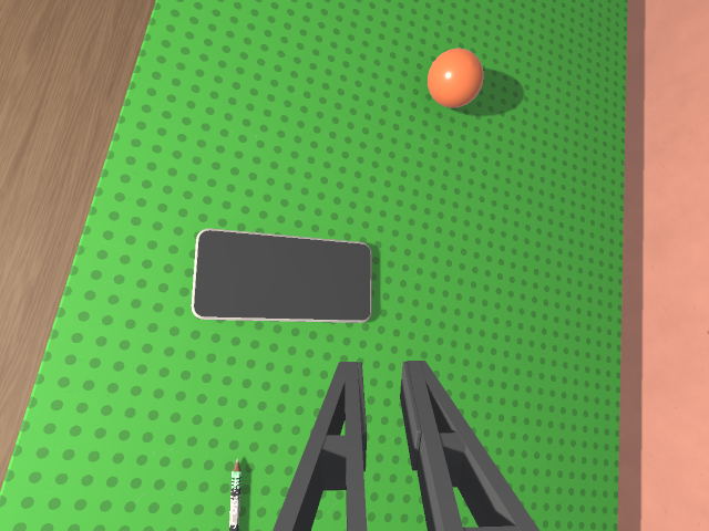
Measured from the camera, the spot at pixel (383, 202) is 0.421 meters away.
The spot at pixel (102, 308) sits 0.322 meters from the camera.
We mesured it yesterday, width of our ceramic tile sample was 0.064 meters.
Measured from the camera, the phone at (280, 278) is 0.365 meters away.
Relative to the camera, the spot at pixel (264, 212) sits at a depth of 0.377 meters.
